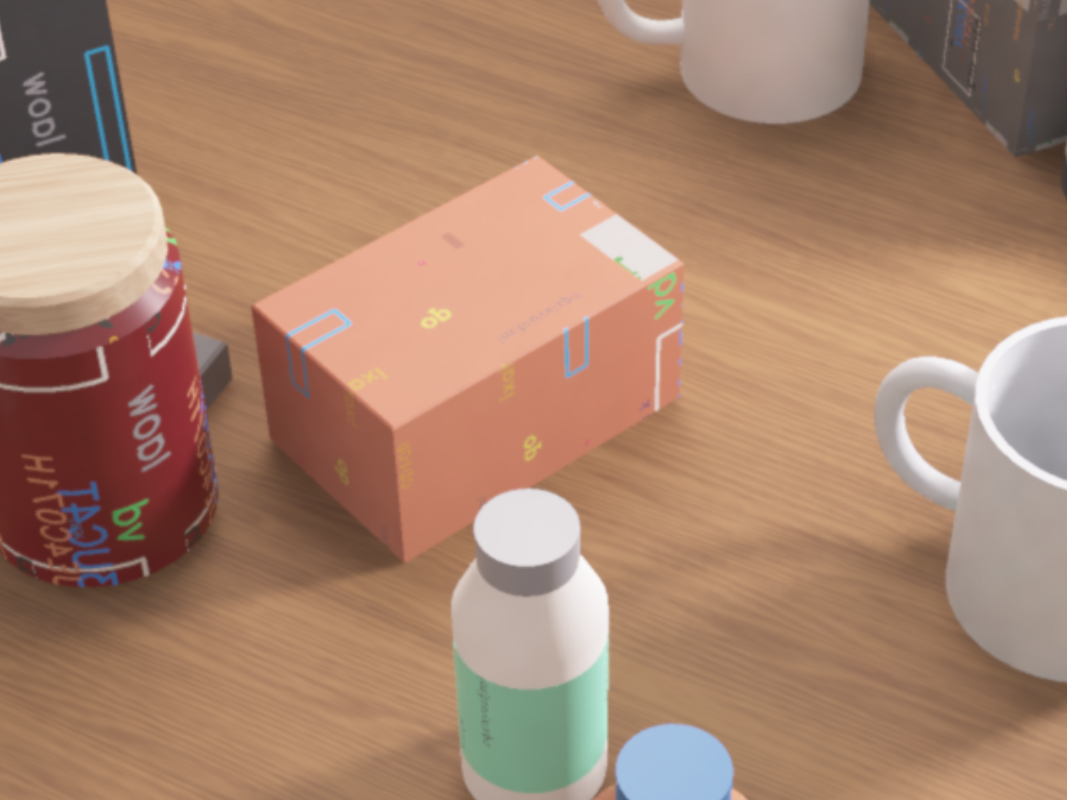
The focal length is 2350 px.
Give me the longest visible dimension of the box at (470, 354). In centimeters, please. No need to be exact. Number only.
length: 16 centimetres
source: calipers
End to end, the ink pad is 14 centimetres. 16
